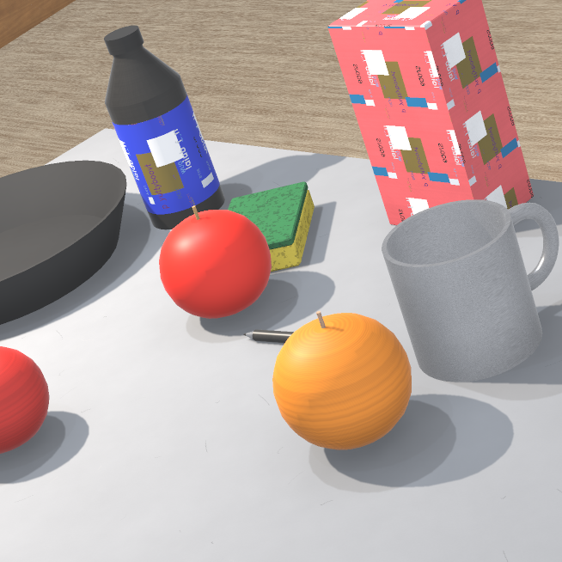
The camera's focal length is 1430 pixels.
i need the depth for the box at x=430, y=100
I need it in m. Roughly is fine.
0.98m.

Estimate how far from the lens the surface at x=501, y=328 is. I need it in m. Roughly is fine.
0.85m.

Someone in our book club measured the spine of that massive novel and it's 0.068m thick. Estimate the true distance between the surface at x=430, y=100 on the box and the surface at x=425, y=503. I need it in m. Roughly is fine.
0.32m.

